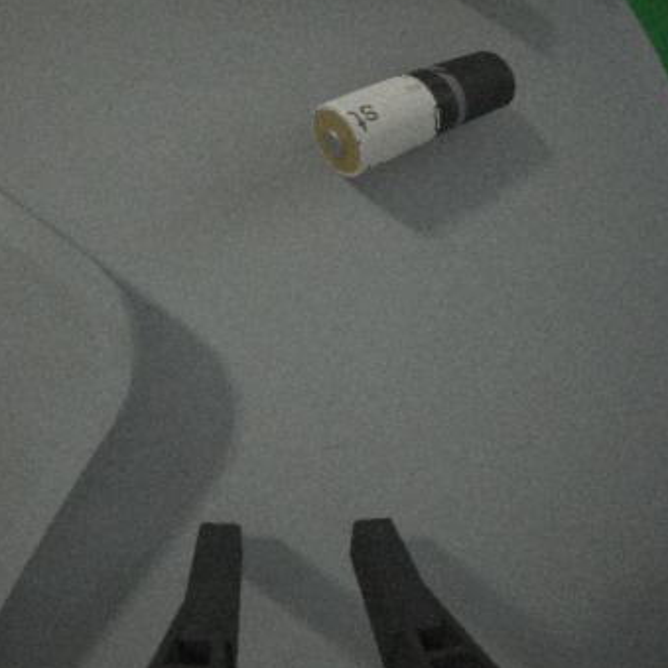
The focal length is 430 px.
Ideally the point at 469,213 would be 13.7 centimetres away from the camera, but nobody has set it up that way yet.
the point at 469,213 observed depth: 13.3 centimetres
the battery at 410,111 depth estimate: 10.3 centimetres
